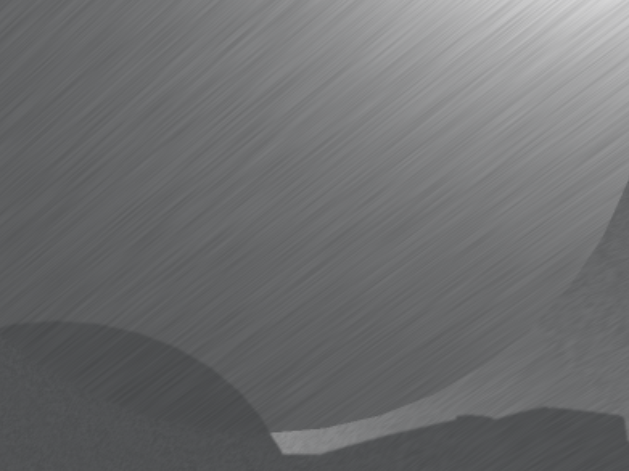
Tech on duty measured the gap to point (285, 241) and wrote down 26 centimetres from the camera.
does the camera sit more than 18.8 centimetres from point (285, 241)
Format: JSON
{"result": true}
